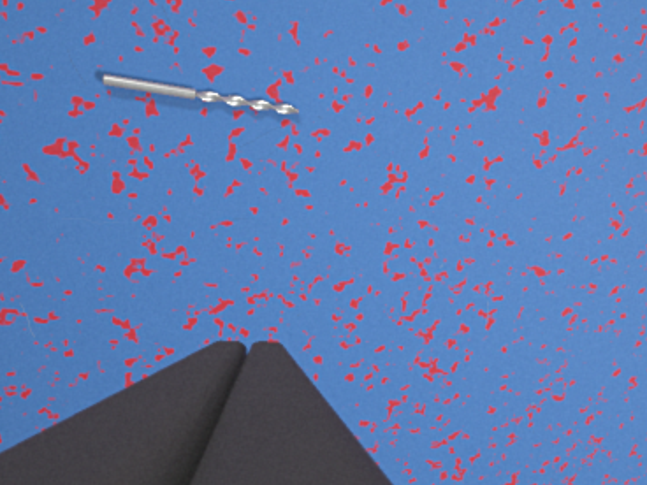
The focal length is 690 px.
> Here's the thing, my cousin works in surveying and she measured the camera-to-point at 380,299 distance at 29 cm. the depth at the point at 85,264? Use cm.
25.6 centimeters
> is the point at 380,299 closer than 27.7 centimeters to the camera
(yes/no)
no
